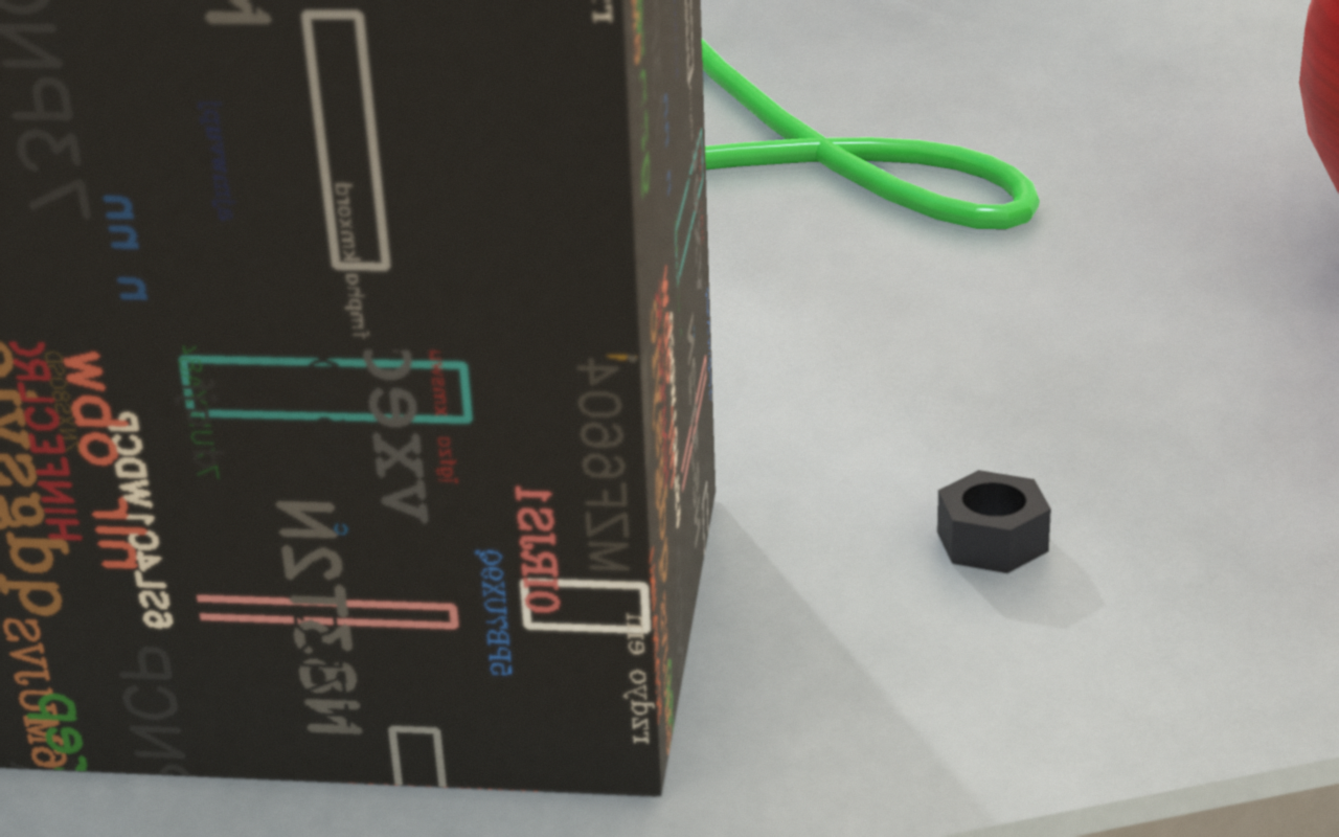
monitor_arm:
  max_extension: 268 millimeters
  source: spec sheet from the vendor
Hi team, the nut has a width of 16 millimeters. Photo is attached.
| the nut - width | 16 millimeters |
